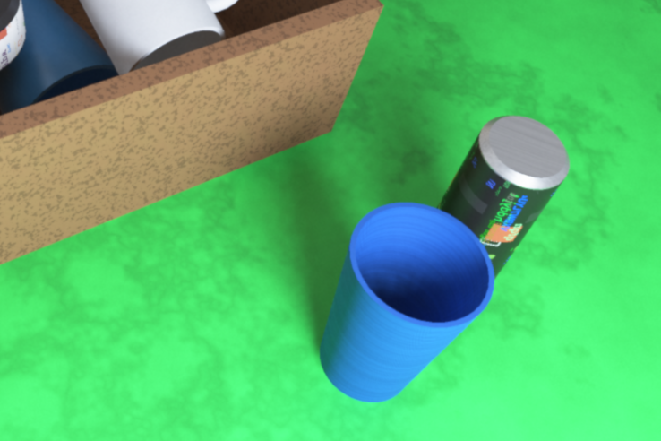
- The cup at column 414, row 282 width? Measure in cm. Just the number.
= 7.4
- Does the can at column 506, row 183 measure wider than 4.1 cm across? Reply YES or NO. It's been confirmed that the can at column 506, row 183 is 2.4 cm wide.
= NO
